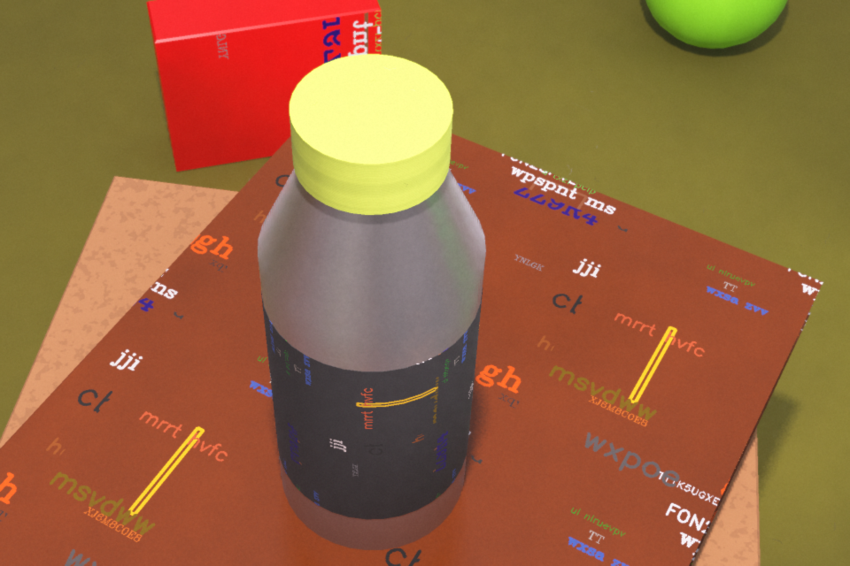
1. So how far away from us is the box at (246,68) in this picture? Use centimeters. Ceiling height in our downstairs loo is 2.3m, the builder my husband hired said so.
about 51.8 cm
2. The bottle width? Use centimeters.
about 4.5 cm
